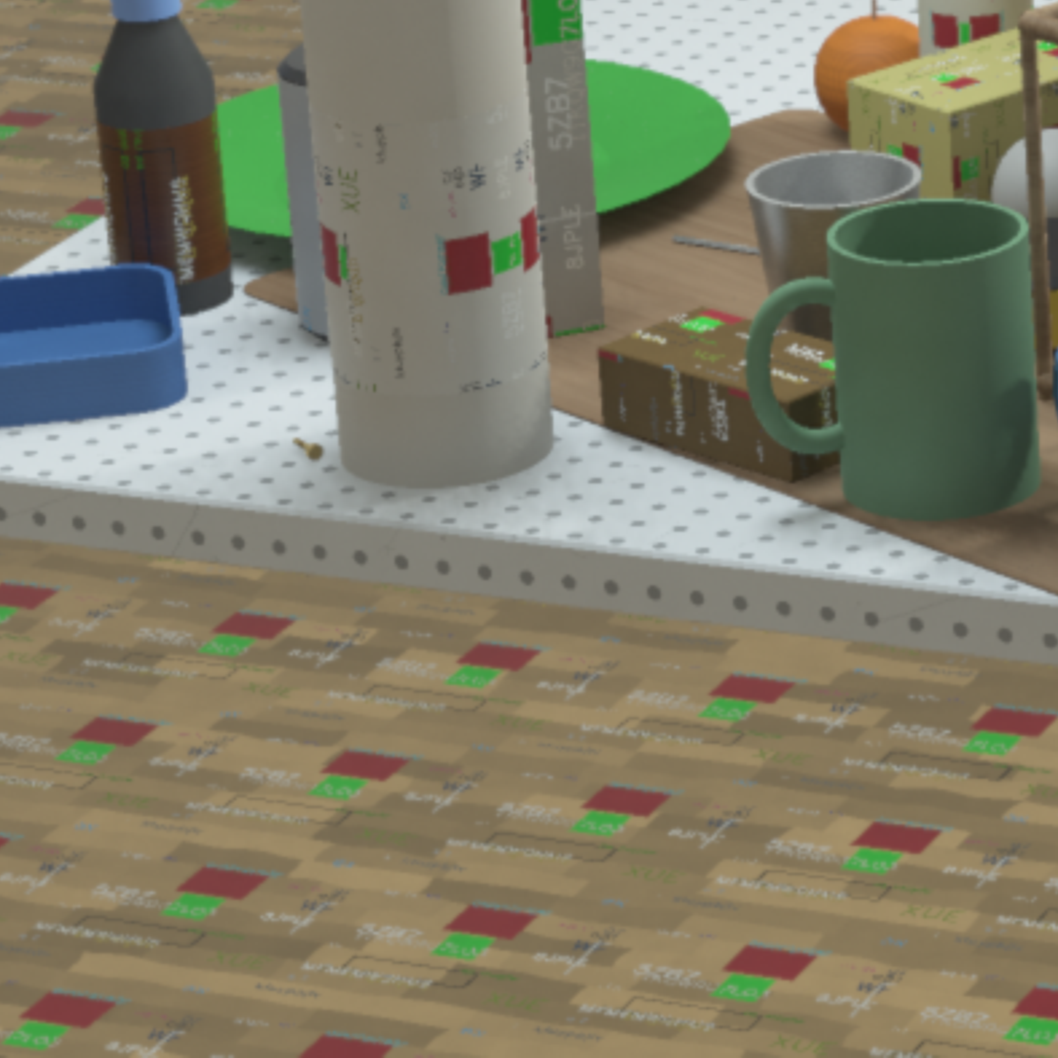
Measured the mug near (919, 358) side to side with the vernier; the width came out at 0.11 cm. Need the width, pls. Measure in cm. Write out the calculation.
0.11 cm can't be right, so I'll go by the picture.
Distance from the camera: about 258.1 cm
Opposite edges: (745, 369), (1032, 354)
Size in the image = sqrt((1032 - 745)^2 + (369 - 354)^2) = 287 px
Focal length: about 6570 px
Real size = distance from the camera * size in the image / focal length = 258.1 * 287 / 6570 = 11.3 cm
